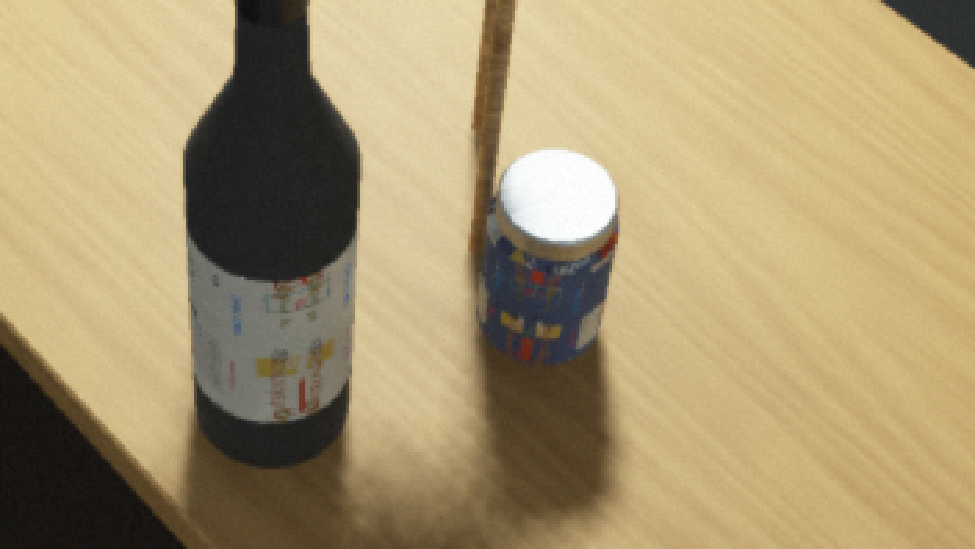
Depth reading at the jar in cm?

99.6 cm

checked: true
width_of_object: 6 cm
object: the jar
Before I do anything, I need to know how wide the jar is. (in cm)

6 cm

